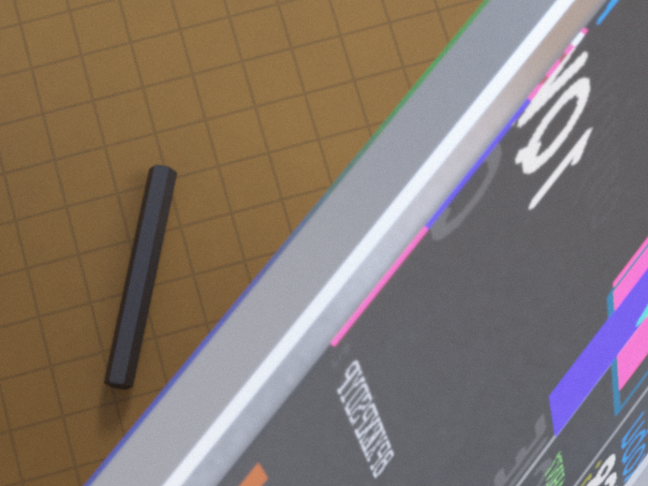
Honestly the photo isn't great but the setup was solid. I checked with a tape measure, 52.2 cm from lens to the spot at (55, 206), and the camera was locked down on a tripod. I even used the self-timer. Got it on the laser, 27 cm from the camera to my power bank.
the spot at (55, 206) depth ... 52.2 cm
